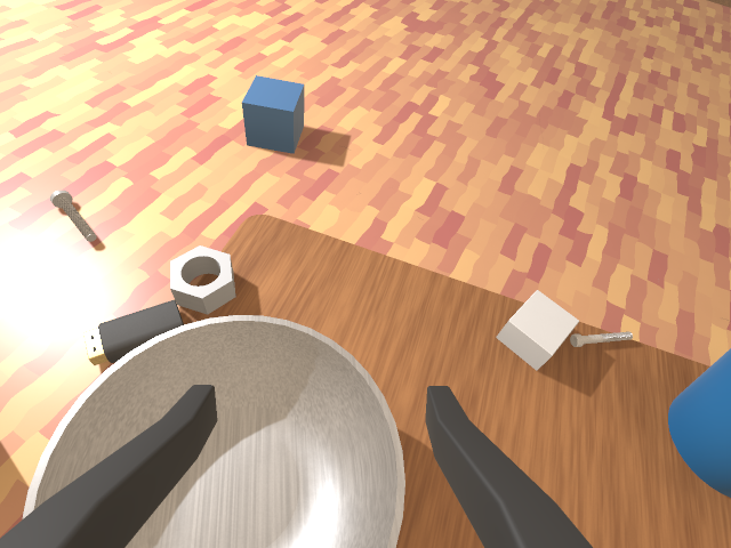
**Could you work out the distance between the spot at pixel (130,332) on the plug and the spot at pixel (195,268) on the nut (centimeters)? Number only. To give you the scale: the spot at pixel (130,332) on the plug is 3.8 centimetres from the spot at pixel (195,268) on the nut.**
3.8

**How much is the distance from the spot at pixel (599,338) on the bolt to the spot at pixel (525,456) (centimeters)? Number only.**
6.6

